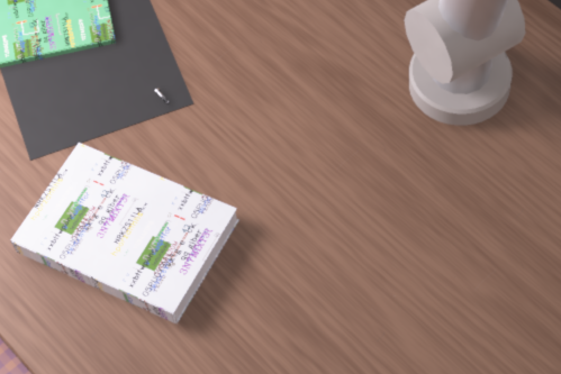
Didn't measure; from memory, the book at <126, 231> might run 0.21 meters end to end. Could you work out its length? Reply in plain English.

The true length of the book at <126, 231>, not its pixel size, is 0.24 meters.

